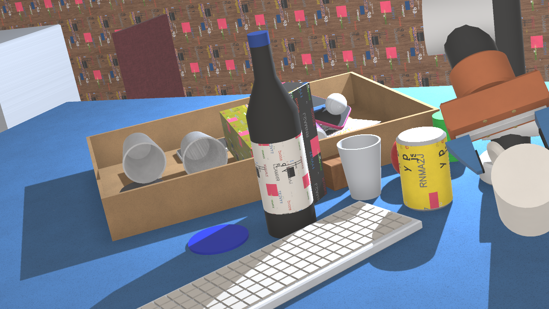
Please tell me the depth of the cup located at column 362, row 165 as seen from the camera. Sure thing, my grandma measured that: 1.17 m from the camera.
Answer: 1.17 m
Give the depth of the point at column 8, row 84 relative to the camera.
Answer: about 2.27 m
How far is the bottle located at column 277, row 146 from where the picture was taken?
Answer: about 1.06 m
